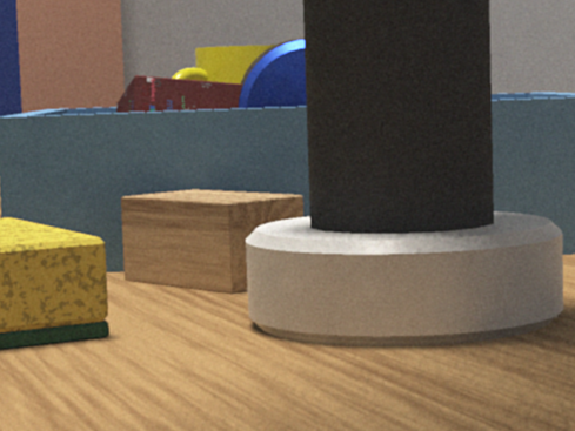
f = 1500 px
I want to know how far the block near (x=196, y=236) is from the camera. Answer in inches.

25in

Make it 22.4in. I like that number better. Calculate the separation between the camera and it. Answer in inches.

25in

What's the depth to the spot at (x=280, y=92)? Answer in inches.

29.9in

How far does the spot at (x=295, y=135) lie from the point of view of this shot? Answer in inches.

27.8in

